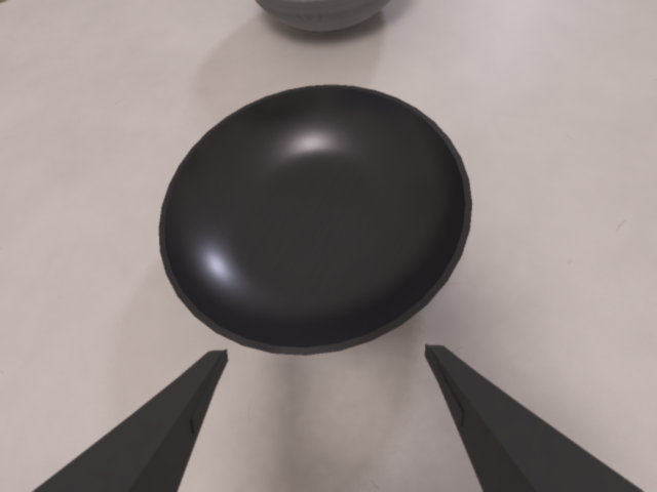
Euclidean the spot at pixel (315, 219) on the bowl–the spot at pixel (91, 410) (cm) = 14.7
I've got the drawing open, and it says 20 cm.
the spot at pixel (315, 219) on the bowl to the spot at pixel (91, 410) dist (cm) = 20
